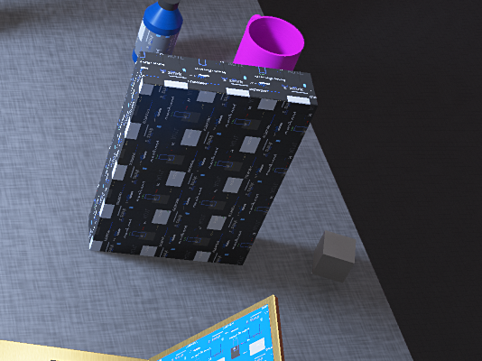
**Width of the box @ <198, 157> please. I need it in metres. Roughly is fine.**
Around 0.2 m, I'd say.

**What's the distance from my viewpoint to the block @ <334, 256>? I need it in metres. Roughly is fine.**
About 1.5 m.

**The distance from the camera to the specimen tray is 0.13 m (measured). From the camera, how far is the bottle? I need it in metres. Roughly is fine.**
I'd estimate 1.7 m.

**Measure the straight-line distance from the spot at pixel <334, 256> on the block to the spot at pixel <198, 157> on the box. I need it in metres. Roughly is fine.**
It's about 0.3 m.

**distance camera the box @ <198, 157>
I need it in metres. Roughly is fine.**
Approximately 1.4 m.

